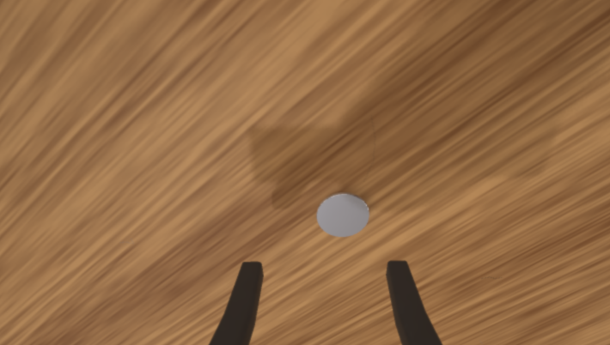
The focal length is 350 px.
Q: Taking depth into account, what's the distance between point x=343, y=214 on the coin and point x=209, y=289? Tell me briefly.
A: The distance from point x=343, y=214 on the coin to point x=209, y=289 is 8.5 cm.
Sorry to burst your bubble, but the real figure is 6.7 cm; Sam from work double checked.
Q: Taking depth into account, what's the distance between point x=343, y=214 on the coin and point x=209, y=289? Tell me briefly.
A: As the crow flies, point x=343, y=214 on the coin to point x=209, y=289 is 6.7 cm.
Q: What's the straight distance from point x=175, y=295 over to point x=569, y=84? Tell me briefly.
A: Point x=175, y=295 and point x=569, y=84 are 16.3 cm apart.
